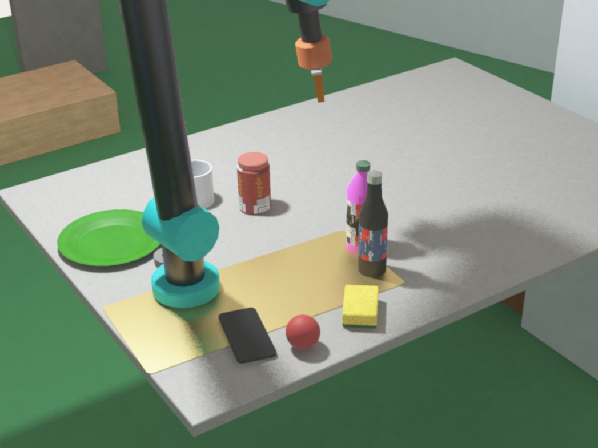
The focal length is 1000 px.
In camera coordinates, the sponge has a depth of 1.96 m.
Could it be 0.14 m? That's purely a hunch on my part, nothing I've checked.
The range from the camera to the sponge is 1.96 m.
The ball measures 0.06 m across.
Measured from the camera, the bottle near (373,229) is 2.04 m away.
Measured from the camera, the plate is 2.25 m away.
